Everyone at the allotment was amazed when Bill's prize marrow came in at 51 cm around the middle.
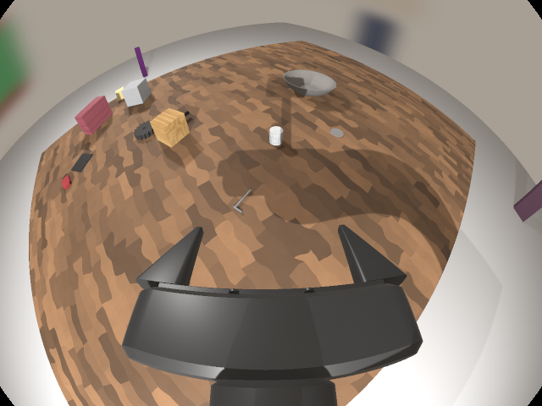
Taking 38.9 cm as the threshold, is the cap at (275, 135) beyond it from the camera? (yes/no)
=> No.
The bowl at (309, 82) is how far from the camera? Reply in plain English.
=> Looks like 44.2 cm.
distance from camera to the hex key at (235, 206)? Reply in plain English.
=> The hex key at (235, 206) sits about 25.2 cm away.
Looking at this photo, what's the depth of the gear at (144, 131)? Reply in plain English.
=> It's 32.3 cm away.
